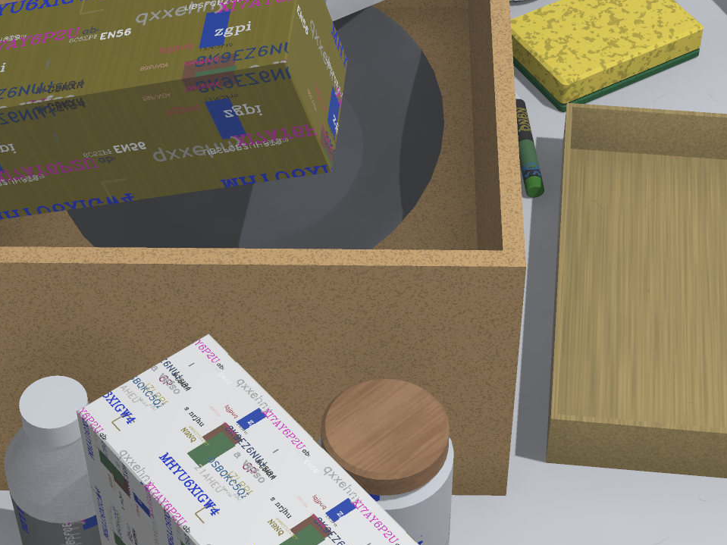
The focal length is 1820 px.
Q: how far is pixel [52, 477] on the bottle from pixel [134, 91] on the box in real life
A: 7.1 inches
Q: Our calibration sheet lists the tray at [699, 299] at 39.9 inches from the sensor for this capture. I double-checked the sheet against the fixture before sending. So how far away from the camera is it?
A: 39.9 inches
